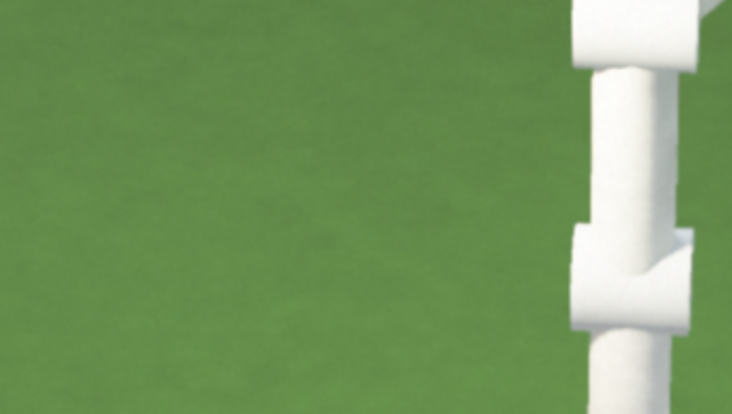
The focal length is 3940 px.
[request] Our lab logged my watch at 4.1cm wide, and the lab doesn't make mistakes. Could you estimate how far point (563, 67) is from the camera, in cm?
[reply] Roughly 488cm.
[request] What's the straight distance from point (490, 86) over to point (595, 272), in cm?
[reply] Roughly 249cm.
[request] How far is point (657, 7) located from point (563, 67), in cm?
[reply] Roughly 264cm.
